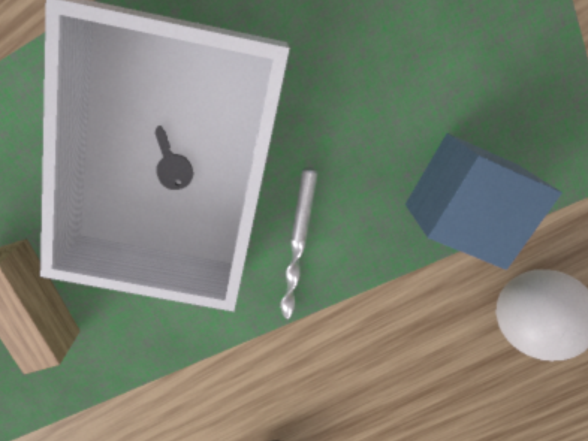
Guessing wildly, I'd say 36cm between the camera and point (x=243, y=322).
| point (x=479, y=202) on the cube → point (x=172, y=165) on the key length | 17.7cm. |
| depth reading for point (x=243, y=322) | 34.9cm. |
